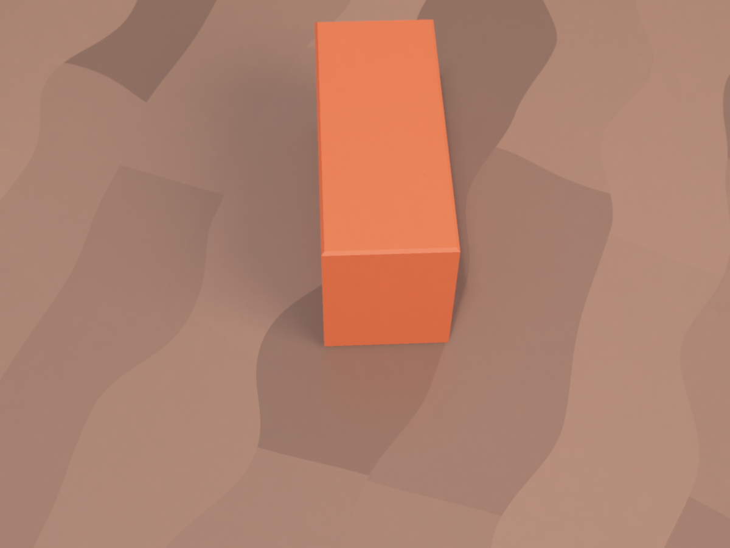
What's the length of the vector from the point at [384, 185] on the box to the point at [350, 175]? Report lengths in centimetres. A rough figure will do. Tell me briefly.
Close to 1 centimeter.

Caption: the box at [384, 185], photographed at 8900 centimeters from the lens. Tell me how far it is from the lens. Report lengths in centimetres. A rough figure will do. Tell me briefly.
8900 centimeters can't be right. It looks like about 29 centimeters.

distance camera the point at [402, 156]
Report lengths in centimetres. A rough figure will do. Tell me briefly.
29 centimeters.

